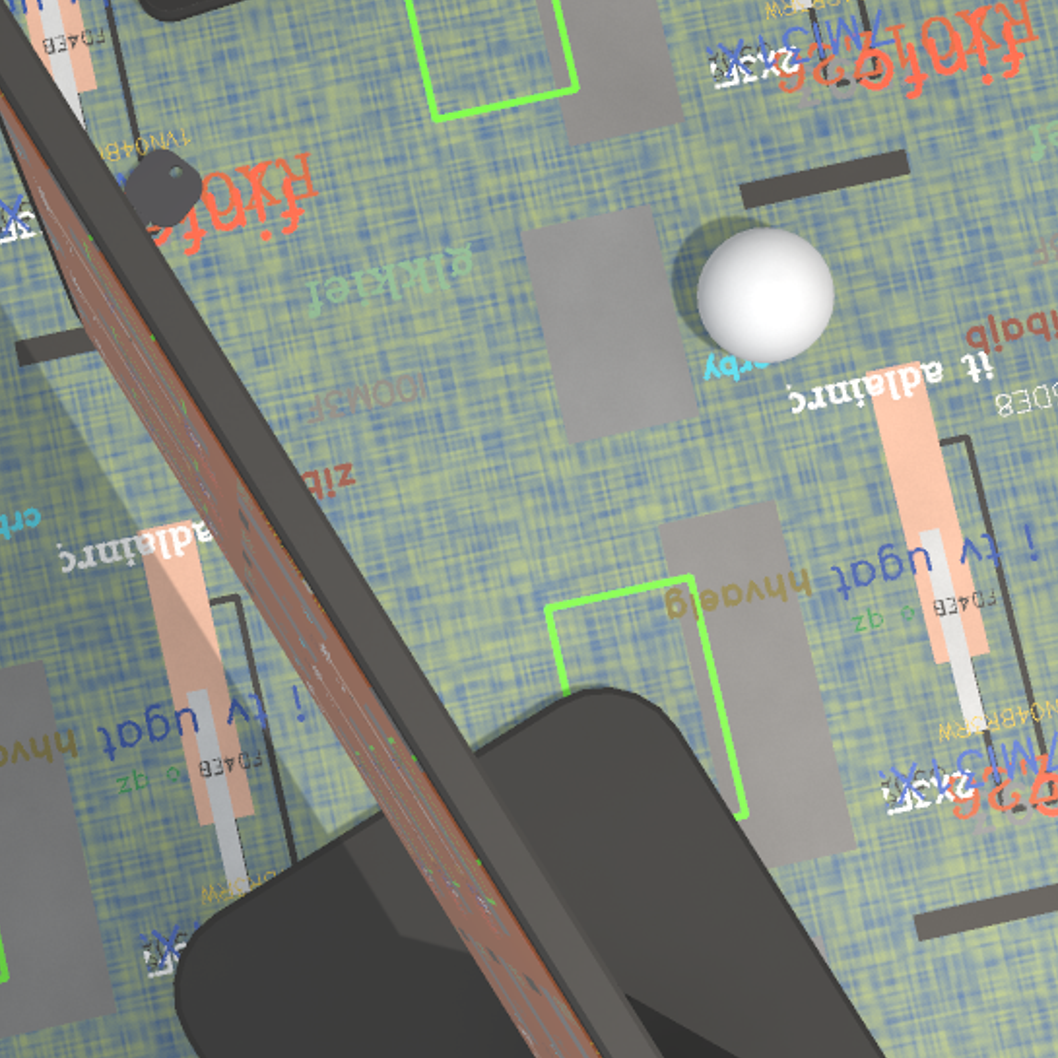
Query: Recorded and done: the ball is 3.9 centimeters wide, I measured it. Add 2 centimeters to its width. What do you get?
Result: That comes to 5.9 centimeters.
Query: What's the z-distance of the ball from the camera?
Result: That's 92.7 centimeters.
